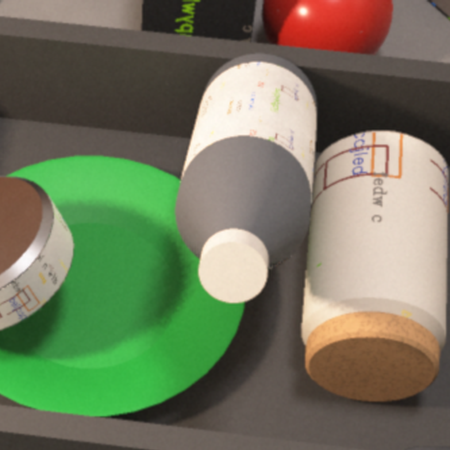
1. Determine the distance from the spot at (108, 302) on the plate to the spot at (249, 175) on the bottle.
roughly 155 mm
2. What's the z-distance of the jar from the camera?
roughly 729 mm
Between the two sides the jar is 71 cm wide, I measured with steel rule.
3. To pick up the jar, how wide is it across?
I think there's been a mix-up: it looks like 71 mm, not 71 cm.
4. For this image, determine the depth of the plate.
roughly 798 mm
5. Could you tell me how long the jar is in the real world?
roughly 143 mm
